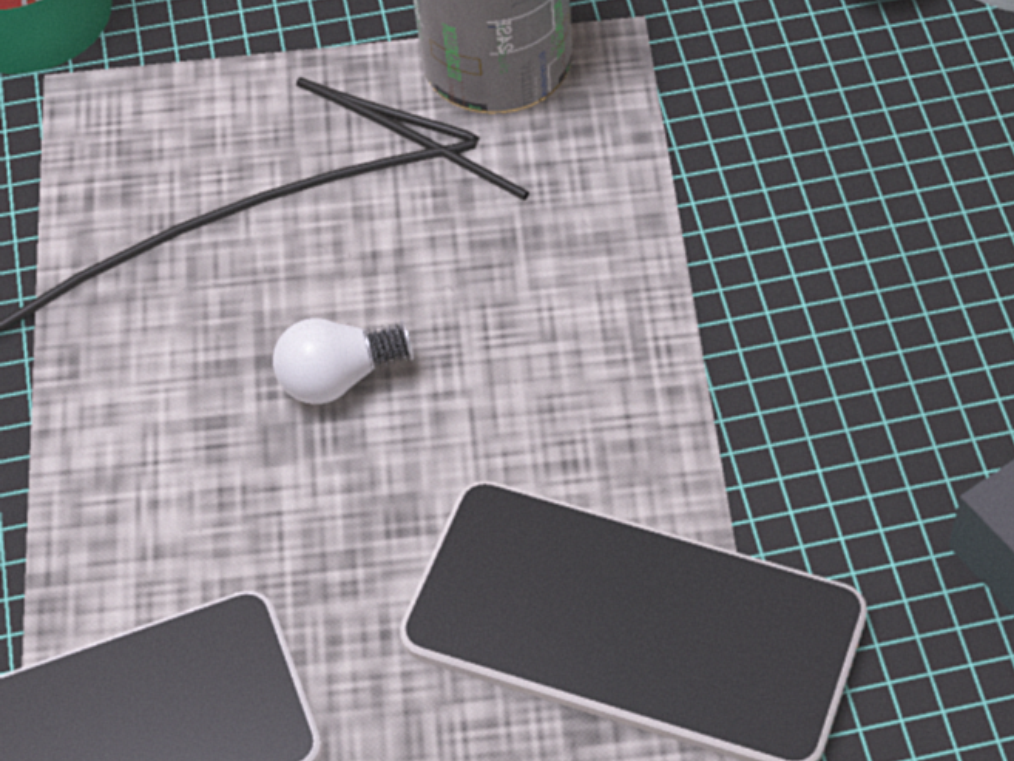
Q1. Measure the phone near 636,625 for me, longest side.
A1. Approx. 6.3 inches

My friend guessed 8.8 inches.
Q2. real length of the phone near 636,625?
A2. Approx. 6.3 inches

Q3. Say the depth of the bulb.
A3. Approx. 32.8 inches

